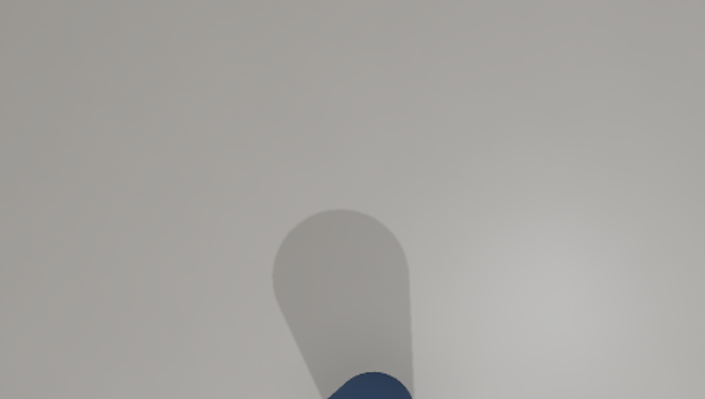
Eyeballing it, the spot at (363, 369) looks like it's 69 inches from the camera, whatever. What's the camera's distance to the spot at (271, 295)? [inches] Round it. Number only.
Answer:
17
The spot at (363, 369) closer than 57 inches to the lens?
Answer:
Yes
